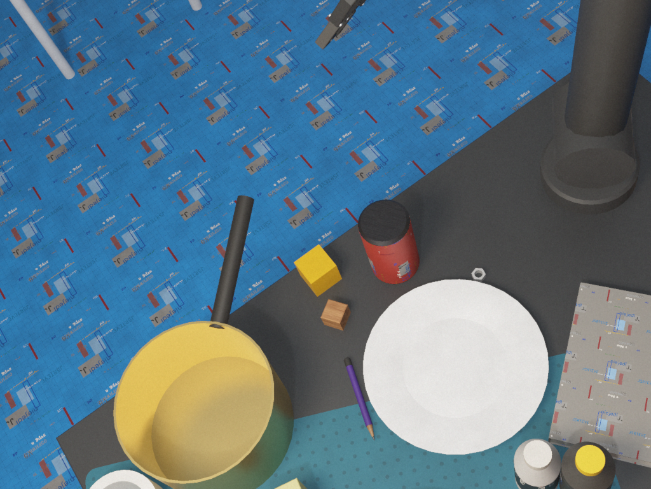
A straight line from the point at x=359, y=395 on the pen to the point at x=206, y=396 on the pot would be 20.6 centimeters long.
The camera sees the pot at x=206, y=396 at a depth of 120.2 centimeters.
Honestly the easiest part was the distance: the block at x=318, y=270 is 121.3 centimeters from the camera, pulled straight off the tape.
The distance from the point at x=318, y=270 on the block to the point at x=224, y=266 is 13.6 centimeters.
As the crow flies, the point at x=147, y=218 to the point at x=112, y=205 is 10 centimeters.
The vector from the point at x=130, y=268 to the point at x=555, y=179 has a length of 115.7 centimeters.
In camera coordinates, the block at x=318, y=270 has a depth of 121.3 centimeters.
